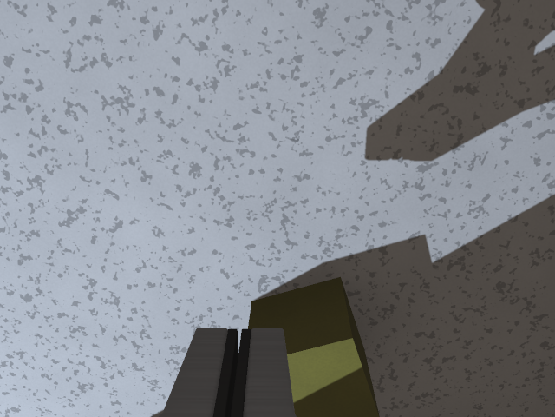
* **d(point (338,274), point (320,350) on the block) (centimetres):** 3.9
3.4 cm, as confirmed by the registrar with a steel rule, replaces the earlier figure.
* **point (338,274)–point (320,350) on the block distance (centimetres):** 3.4
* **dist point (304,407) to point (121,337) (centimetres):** 7.4
